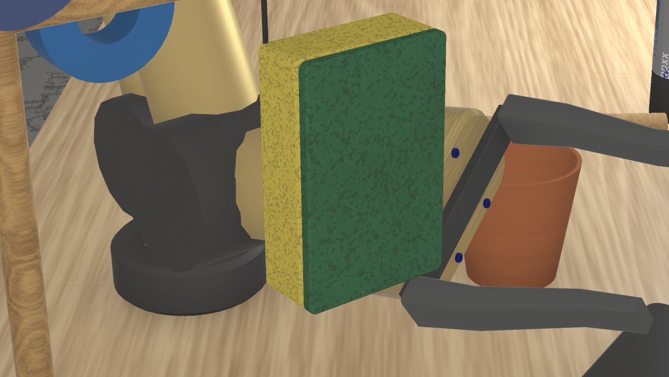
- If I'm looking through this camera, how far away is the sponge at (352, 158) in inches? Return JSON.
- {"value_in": 22.5}
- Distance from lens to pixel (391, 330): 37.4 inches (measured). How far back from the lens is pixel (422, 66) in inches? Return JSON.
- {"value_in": 22.8}
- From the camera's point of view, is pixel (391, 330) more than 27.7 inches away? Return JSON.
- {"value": true}
